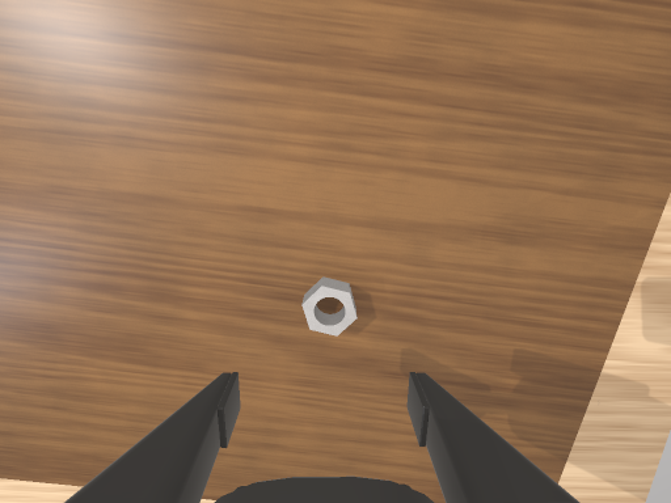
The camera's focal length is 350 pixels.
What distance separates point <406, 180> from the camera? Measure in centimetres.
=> 22
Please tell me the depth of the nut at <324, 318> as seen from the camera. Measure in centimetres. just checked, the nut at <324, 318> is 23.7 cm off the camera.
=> 23.7
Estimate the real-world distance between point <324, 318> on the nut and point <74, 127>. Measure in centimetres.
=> 19.5
